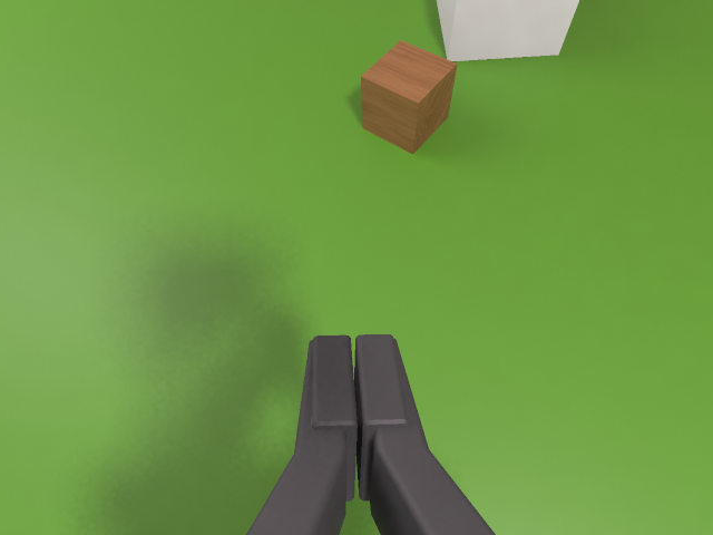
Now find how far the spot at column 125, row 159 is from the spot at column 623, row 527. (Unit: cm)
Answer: 32.8
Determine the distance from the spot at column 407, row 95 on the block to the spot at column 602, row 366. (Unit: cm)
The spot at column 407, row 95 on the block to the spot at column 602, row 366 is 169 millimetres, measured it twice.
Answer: 16.9
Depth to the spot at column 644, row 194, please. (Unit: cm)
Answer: 26.7
